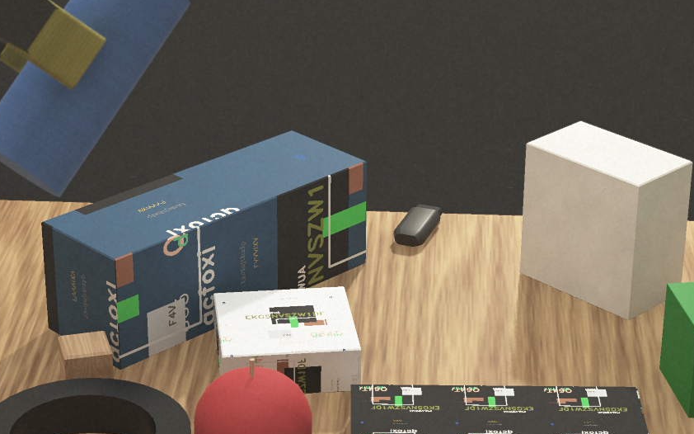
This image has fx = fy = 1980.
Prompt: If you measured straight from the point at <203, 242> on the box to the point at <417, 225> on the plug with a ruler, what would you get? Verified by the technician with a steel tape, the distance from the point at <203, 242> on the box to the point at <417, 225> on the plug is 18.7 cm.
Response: It comes to 18.7 cm.

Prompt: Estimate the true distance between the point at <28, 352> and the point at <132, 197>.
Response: 11.1 cm

